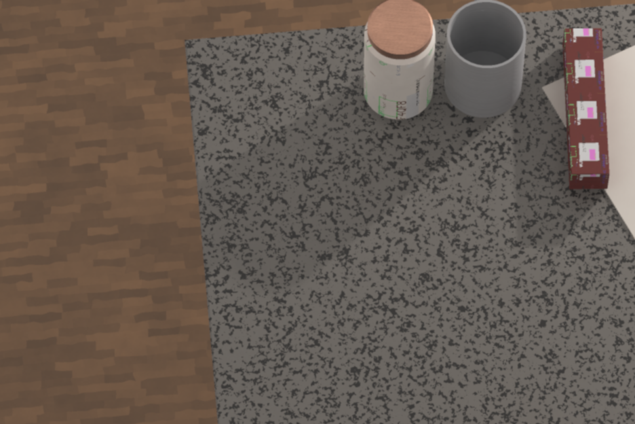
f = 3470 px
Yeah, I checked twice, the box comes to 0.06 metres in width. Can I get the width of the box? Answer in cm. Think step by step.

True size ≈ 6.0 cm (from the question)
No estimate is needed, so the answer is 6.0 cm.
